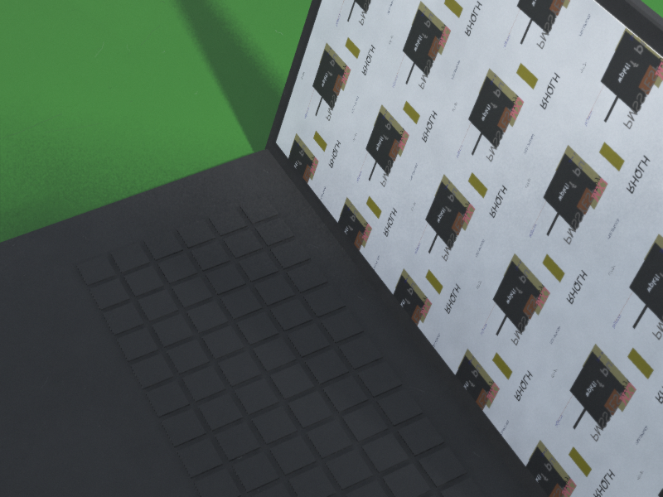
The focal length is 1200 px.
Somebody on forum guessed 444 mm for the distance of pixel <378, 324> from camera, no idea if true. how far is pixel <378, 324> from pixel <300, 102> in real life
138 mm
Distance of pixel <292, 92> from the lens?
672 mm
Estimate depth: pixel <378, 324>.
608 mm
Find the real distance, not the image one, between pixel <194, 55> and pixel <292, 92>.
134 mm
